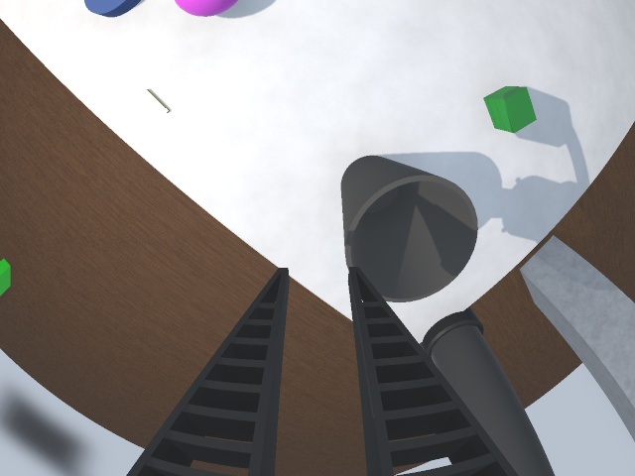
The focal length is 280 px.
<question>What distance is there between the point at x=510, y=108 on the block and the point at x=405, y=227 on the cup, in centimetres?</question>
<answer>14.4 centimeters</answer>
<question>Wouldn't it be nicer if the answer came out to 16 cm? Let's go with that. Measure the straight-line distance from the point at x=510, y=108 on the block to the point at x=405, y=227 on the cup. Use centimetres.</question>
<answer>14.4 centimeters</answer>
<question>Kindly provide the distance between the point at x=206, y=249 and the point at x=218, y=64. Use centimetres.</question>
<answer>115.9 centimeters</answer>
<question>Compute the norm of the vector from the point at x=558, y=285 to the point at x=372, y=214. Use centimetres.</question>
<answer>156.6 centimeters</answer>
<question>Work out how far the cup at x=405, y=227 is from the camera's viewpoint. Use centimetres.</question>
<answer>21.8 centimeters</answer>
